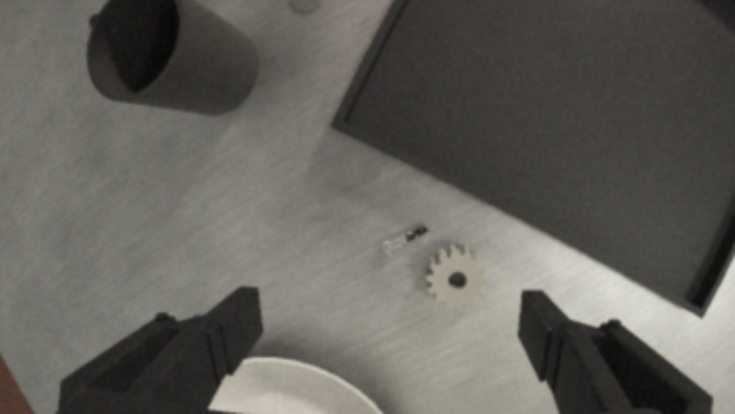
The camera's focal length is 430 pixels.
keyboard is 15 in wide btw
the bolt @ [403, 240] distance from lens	11 in
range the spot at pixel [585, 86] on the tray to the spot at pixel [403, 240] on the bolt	6 in
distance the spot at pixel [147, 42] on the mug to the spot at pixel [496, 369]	13 in
